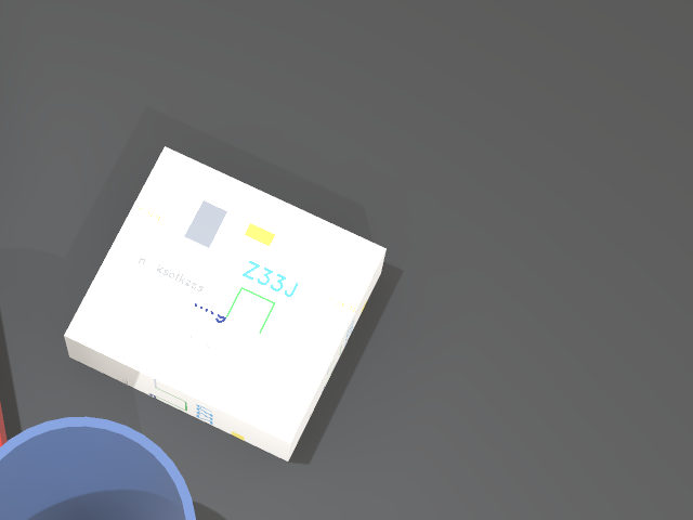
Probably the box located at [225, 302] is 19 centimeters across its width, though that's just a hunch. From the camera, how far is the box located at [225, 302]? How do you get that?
Real span ≈ 8.6 cm
Opposite edges: (111, 247), (339, 356)
Span in pixels = sqrt((339 - 111)^2 + (356 - 247)^2) = 253 px
Focal length ≈ 2210 px
Distance from the camera = focal length * real span / span in pixels = 2210 * 8.6 / 253 = 75.1 cm
